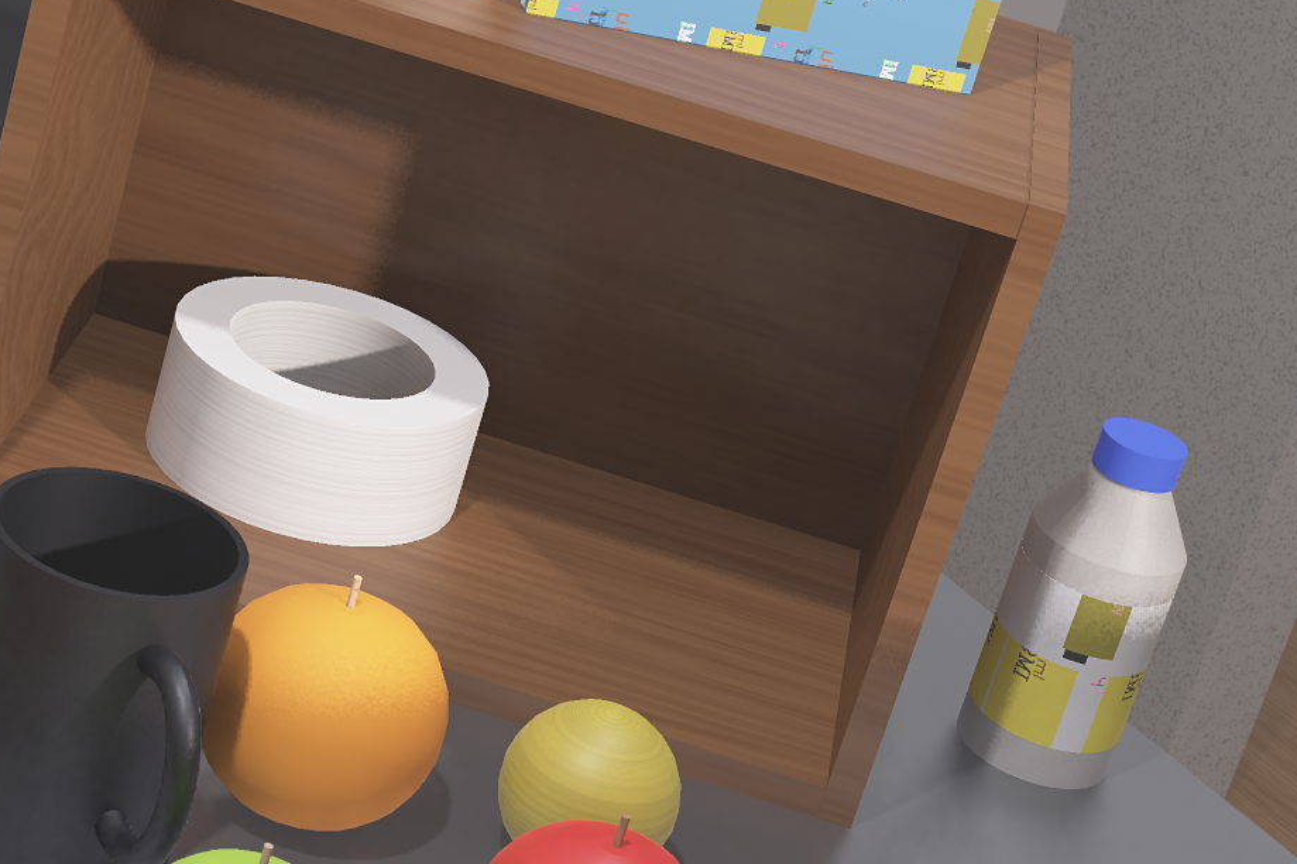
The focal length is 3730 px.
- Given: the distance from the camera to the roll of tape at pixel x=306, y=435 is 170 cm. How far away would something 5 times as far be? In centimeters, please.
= 850
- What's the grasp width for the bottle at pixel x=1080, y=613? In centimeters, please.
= 7.2
